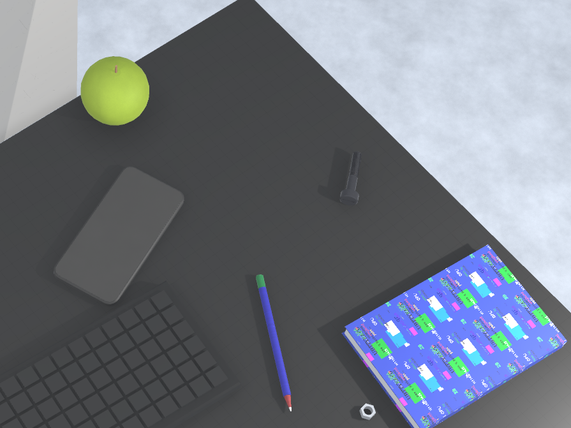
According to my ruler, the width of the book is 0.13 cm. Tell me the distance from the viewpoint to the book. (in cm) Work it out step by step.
0.13 cm can't be right, so I'll go by the picture.
Real size ≈ 12.7 cm
Edge pixels: (421, 283), (488, 392)
Size in the image = √((488 - 421)² + (392 - 283)²) = 128 px
Focal length ≈ 1250 px
Distance = focal length × real size / size in the image = 1250 × 12.7 / 128 = 124.0 cm
